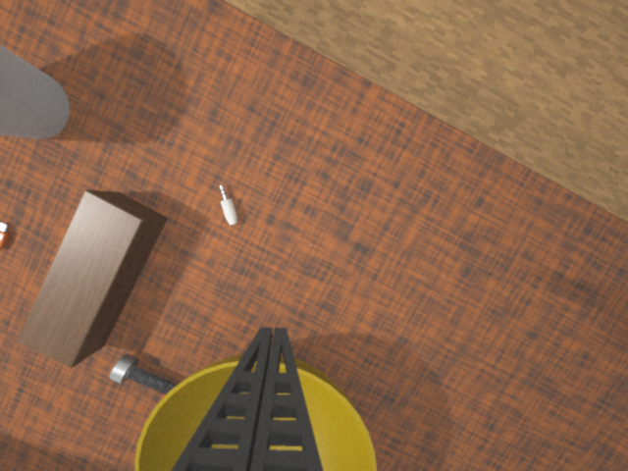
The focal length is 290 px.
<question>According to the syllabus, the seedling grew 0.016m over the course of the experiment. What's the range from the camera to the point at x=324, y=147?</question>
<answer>0.257m</answer>
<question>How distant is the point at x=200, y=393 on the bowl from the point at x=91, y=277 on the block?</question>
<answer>0.133m</answer>
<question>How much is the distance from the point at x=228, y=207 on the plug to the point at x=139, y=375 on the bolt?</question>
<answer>0.172m</answer>
